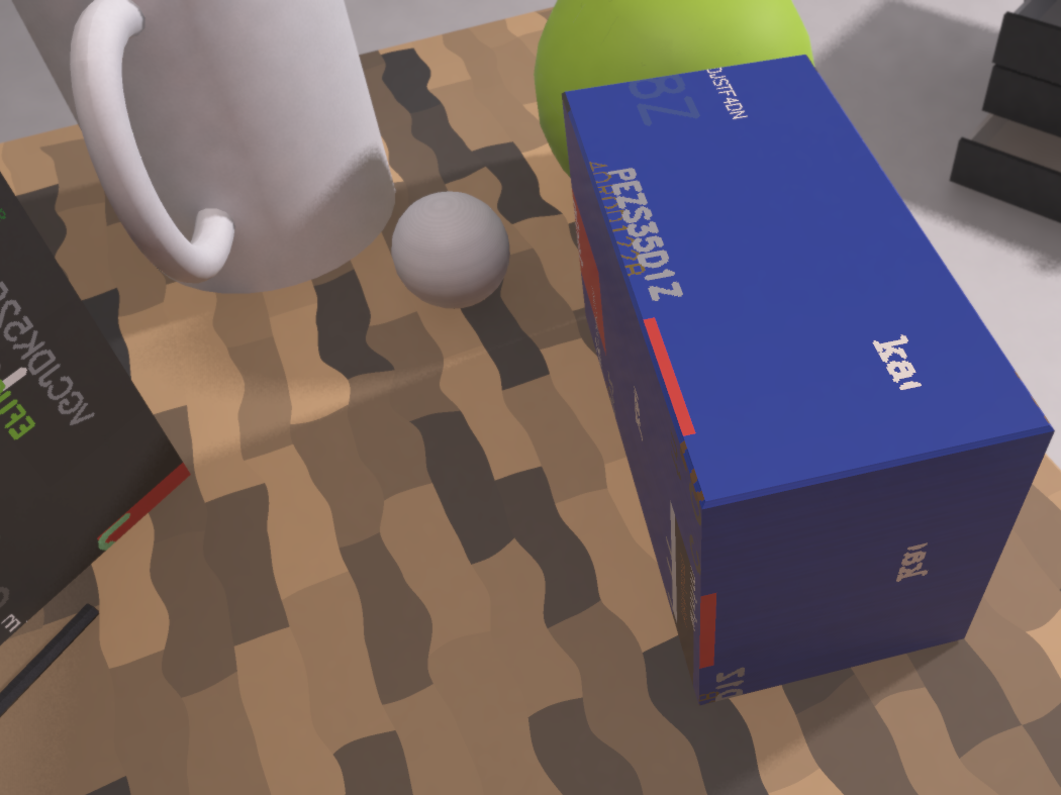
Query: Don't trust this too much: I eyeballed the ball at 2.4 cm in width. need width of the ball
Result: 3.1 cm
